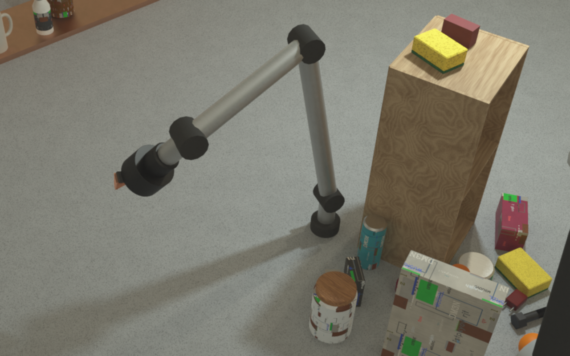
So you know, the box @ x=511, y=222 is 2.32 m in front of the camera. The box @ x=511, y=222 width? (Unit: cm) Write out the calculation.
Depth = 232.0 cm, as given
Edges: (495, 222), (527, 222)
Apparent size = 527 − 495 = 32 px
Focal length ≈ 790 px
True size = depth × apparent size ÷ focal length = 232.0 × 32 ÷ 790 = 9.4 cm
